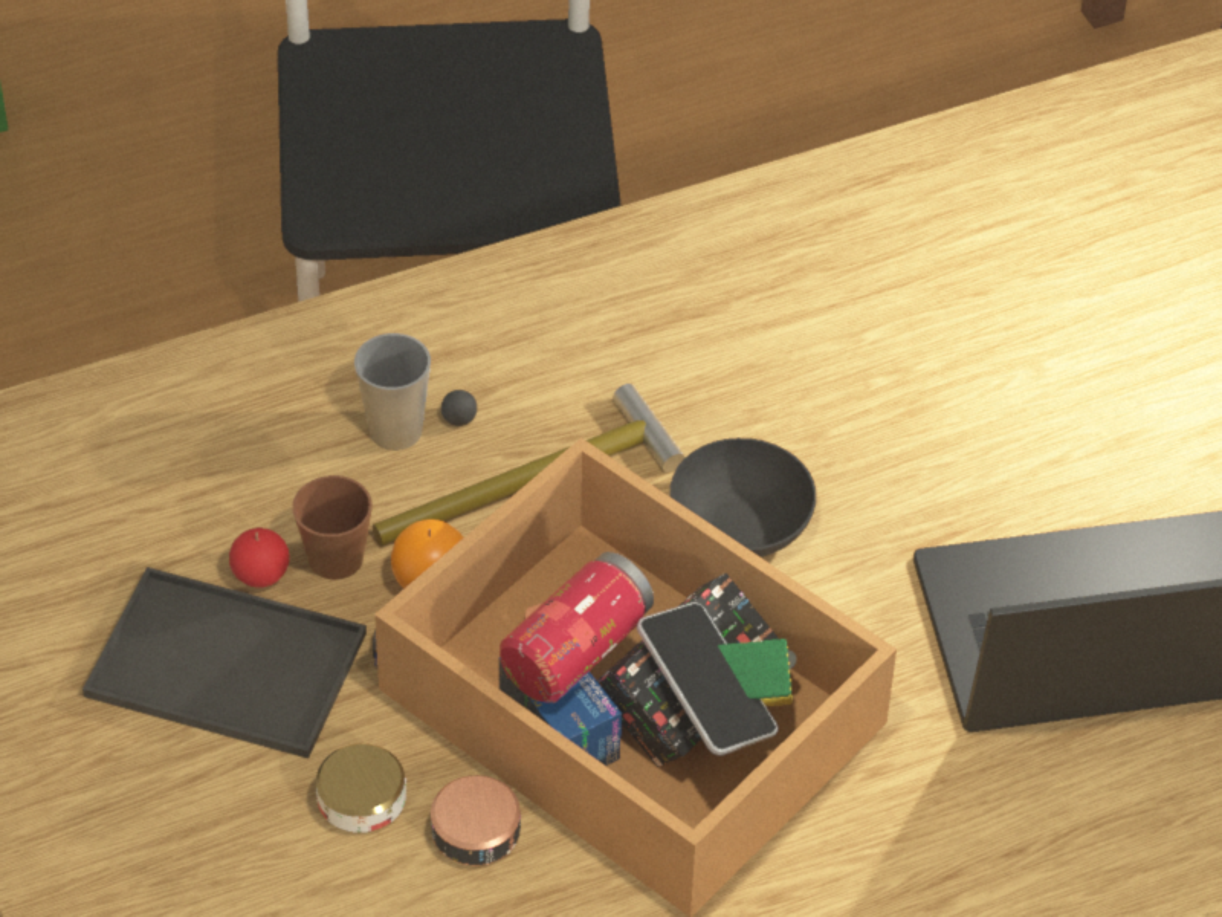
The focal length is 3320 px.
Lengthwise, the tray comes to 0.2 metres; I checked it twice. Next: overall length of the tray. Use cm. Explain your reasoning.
Real size ≈ 20.0 cm (your figure)
So the length is 20.0 cm.
